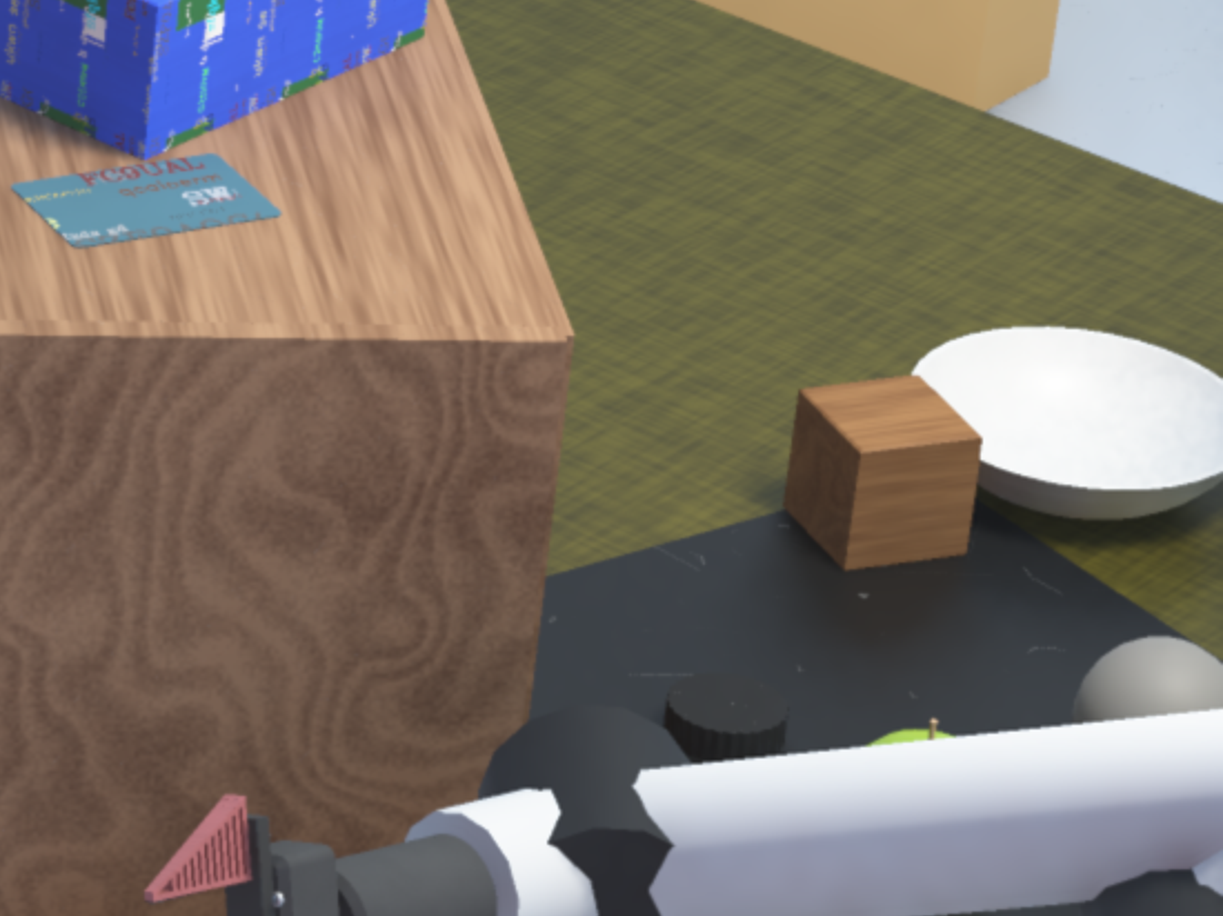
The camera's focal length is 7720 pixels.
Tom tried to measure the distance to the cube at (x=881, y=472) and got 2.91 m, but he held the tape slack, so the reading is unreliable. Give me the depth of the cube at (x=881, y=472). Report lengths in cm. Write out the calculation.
Real size ~ 8.3 cm
Endpoints: (785, 484), (979, 460)
Size in pixels = sqrt((979 - 785)**2 + (484 - 460)**2) = 195 px
Depth = focal length * real size / size in pixels = 7720 * 8.3 / 195 = 328.6 cm
